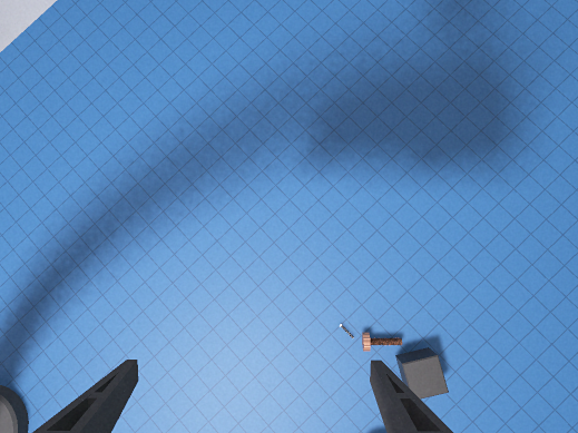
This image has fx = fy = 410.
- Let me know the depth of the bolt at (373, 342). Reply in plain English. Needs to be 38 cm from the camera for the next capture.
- In camera coordinates, the bolt at (373, 342) has a depth of 43.8 cm.
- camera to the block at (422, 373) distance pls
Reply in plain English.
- Seen from the camera, the block at (422, 373) lies at a depth of 40.9 cm.
